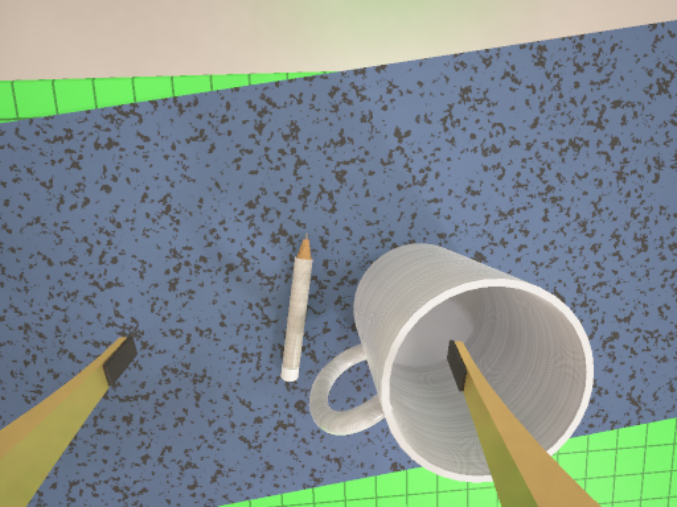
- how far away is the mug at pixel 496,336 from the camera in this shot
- Roughly 9 inches from the viewpoint.
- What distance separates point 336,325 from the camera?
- The depth is 10 inches.
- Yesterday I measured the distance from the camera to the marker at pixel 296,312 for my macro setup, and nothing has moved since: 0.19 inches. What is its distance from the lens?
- I think there's been a mix-up: it looks like 9.5 inches, not 0.19 inches.
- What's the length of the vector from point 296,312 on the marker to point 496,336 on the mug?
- Looks like 4.8 inches.
